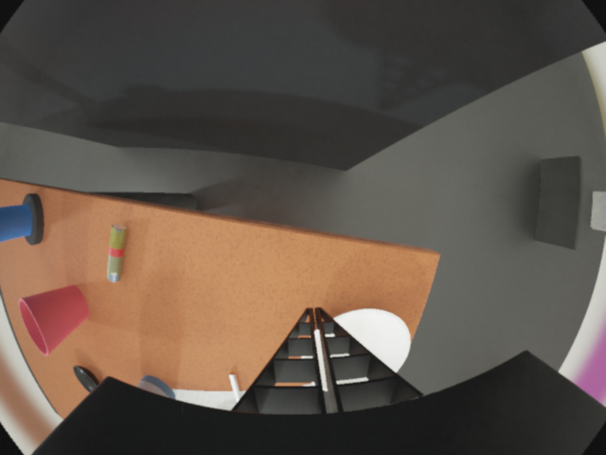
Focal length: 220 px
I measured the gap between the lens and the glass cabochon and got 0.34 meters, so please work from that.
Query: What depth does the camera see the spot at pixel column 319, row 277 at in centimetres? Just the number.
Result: 20.4
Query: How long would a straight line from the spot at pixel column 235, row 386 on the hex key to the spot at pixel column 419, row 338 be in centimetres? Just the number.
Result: 109.8
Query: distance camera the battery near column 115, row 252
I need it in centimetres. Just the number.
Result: 18.1
